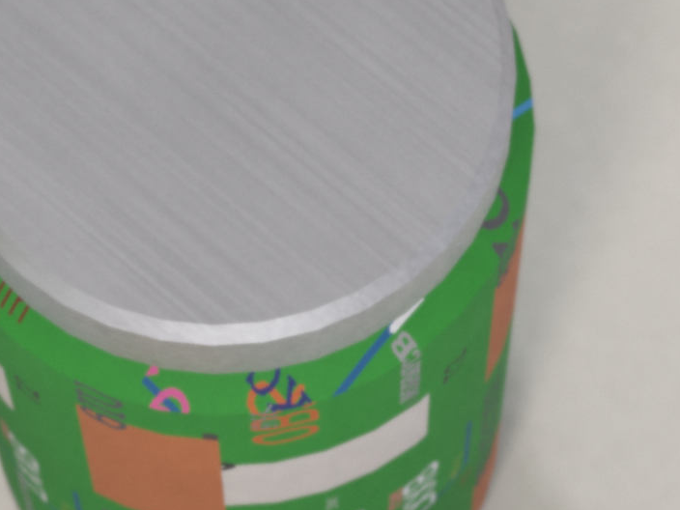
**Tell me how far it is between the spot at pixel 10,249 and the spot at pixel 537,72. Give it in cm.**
19 cm

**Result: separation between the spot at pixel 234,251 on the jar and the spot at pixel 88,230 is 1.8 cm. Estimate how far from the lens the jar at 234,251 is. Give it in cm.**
44.6 cm

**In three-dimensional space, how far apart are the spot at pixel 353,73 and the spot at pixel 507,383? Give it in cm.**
14.4 cm

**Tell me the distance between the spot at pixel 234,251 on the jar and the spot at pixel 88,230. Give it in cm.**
1.8 cm

